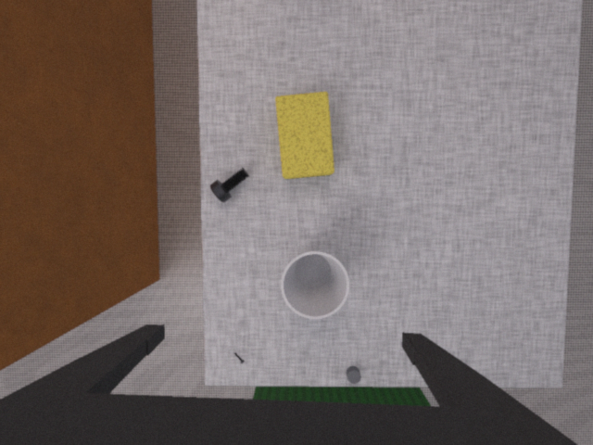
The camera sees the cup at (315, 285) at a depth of 48.8cm.
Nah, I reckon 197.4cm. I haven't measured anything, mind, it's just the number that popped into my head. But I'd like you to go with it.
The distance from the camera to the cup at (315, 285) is 48.8cm.
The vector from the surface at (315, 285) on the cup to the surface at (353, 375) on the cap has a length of 13.6cm.
